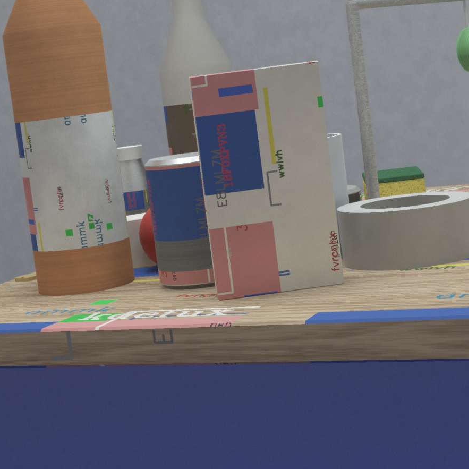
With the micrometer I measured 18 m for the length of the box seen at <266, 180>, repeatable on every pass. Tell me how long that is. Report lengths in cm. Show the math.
18 m can't be right, so I'll go by the picture.
Depth ≈ 96.0 cm
Edges: (253, 68), (281, 292)
Apparent span = √((281 − 253)² + (292 − 68)²) = 226 px
Focal length ≈ 1240 px
Physical span = depth × apparent span ÷ focal length = 96.0 × 226 ÷ 1240 = 17.5 cm
